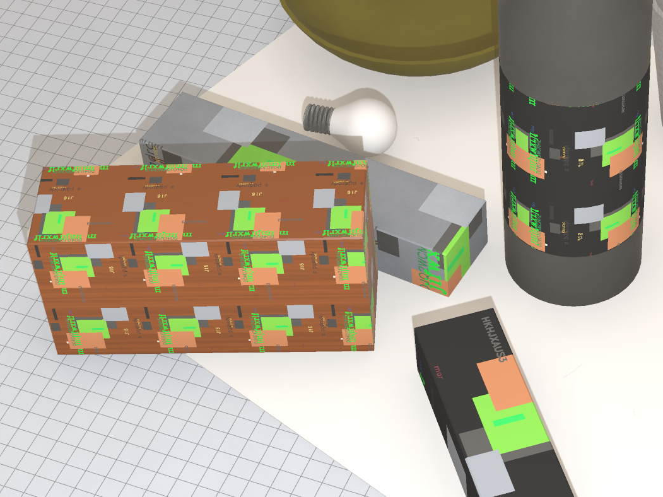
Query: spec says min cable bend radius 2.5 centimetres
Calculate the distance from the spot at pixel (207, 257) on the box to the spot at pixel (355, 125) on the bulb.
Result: Approximately 16.8 centimetres
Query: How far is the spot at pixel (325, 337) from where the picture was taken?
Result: Approximately 109.7 centimetres
